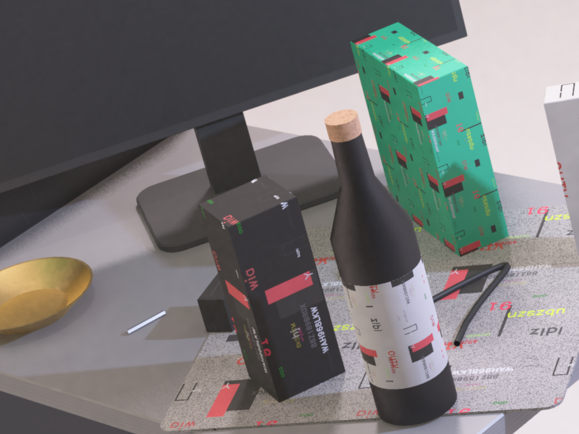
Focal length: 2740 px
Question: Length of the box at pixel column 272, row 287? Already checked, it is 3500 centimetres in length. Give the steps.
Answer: 3500 centimetres can't be right, so I'll go by the picture.
Depth: about 260.6 cm
Edges: (242, 185), (303, 390)
Apparent size = sqrt((303 - 242)^2 + (390 - 185)^2) = 214 px
Real size = depth * apparent size / focal length = 260.6 * 214 / 2740 = 20.4 cm
